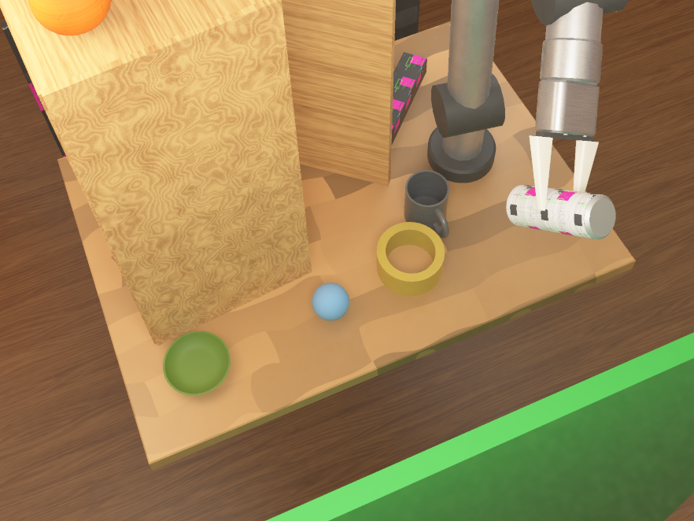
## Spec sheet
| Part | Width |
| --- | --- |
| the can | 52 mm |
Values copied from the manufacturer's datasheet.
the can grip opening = 52 mm
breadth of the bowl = 100 mm
